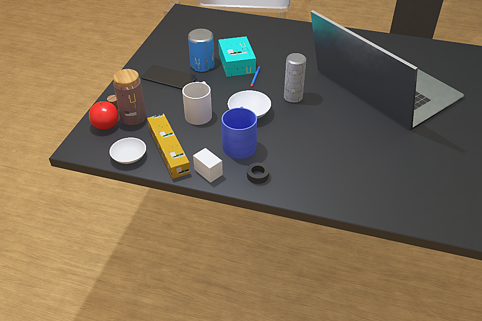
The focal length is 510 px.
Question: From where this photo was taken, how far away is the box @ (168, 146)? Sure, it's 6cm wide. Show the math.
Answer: True span ≈ 6.0 cm (from the question)
Edge pixels: (158, 150), (178, 141)
Apparent span = √((178 − 158)² + (150 − 141)²) = 22 px
Distance from the camera = focal length × true span ÷ apparent span = 510 × 6.0 ÷ 22 = 139.1 cm
